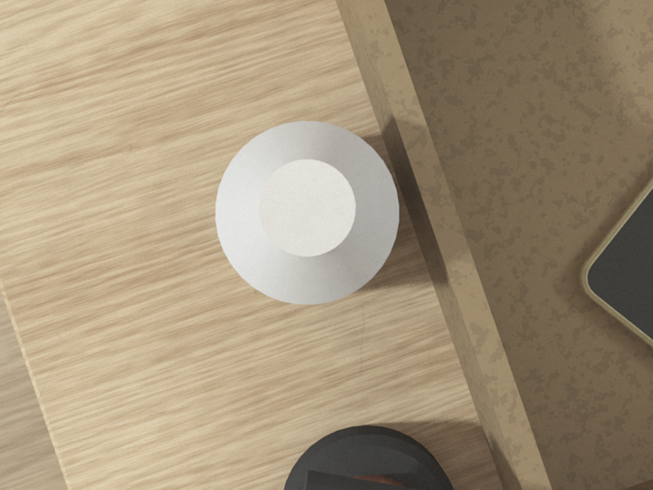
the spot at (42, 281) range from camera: 0.528 metres
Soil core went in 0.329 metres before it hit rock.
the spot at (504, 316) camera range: 0.527 metres
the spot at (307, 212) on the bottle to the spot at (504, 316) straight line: 0.163 metres
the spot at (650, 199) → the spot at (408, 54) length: 0.116 metres
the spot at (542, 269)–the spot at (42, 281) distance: 0.209 metres
